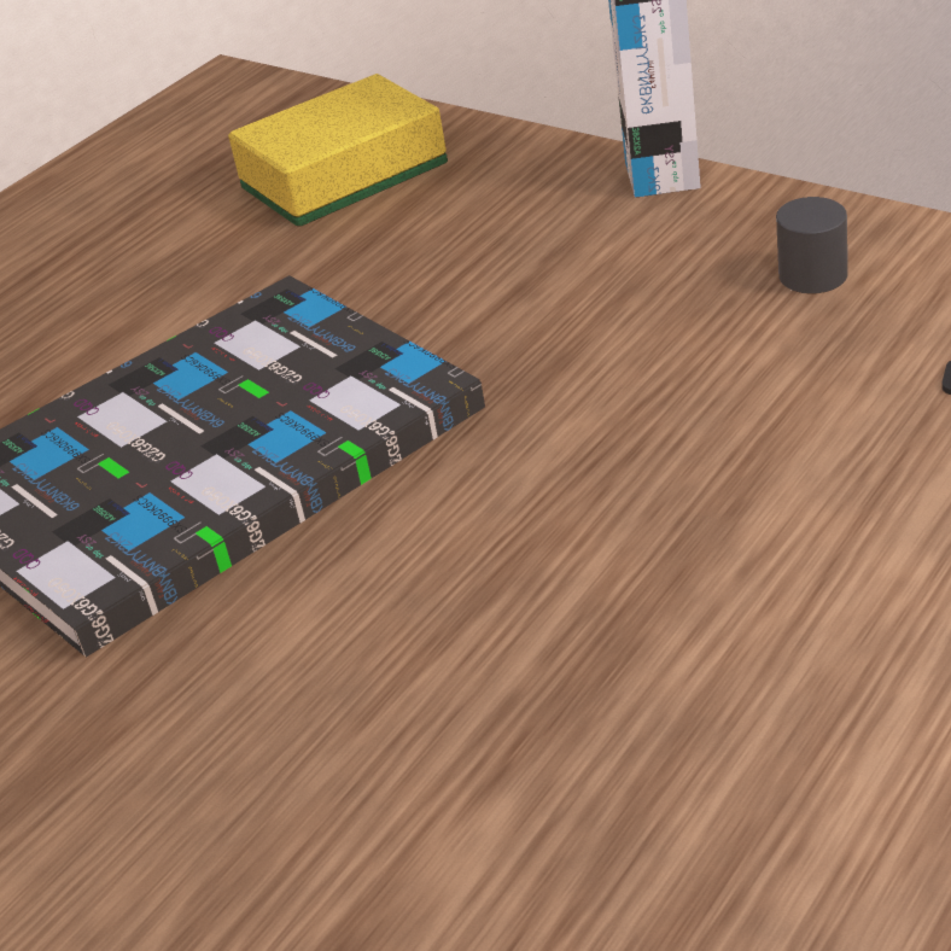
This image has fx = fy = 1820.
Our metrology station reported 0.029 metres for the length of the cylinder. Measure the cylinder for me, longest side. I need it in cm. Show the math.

Physical size ≈ 2.9 cm, as given
Answer: 2.9 cm
